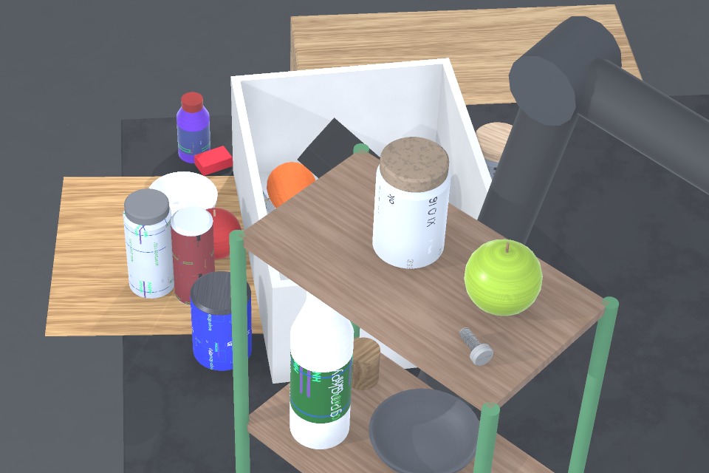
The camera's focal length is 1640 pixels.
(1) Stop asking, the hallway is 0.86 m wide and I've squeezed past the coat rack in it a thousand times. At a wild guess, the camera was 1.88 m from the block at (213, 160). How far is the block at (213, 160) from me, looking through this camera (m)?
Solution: 2.31 m.
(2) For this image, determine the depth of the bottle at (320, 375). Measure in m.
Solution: 1.55 m.
